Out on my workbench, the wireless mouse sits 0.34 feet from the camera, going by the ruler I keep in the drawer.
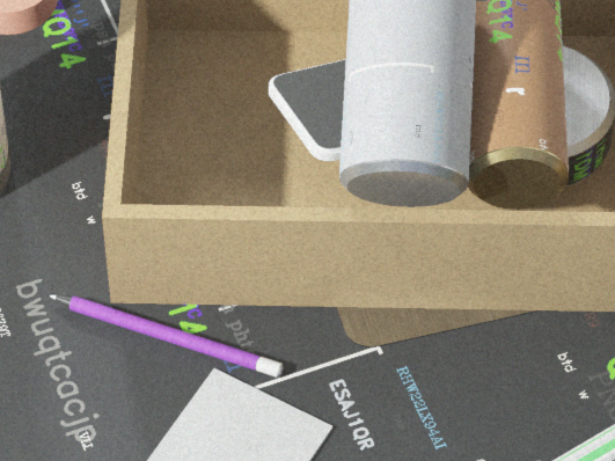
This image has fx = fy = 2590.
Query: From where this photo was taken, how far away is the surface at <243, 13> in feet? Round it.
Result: Maybe 5 feet.
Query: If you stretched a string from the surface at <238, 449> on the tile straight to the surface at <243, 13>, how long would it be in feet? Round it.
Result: Around 1 foot, point to point.
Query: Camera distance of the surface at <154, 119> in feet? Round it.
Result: Its depth is about 5 feet.
